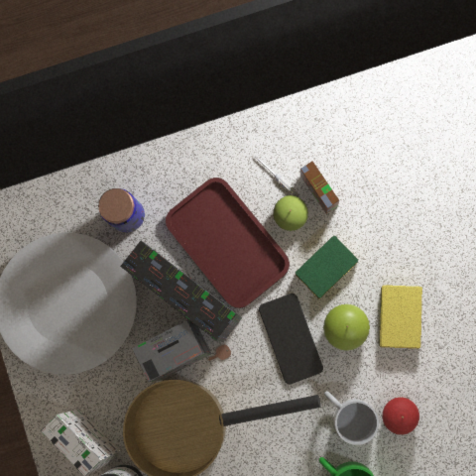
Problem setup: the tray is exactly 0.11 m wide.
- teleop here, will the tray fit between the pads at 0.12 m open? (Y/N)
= Y.
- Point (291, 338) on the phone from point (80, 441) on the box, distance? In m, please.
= 0.34
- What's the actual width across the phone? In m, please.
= 0.06
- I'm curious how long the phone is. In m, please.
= 0.12
